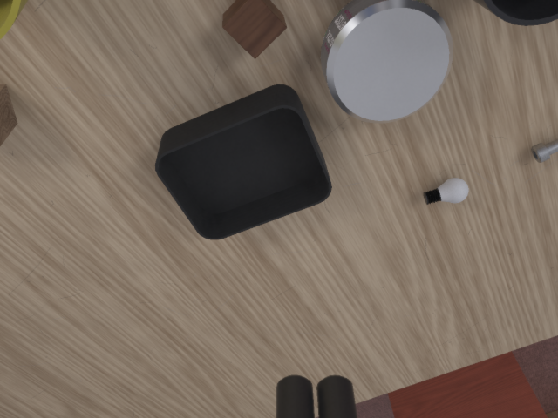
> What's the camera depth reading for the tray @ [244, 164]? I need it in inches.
15.4 in.
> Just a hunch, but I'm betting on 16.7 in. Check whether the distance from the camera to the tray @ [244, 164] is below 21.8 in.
Yes.
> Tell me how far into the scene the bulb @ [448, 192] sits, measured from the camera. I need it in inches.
16 in.
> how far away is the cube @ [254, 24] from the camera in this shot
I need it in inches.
11.8 in.
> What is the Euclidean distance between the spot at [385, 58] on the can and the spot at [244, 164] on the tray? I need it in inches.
5.5 in.
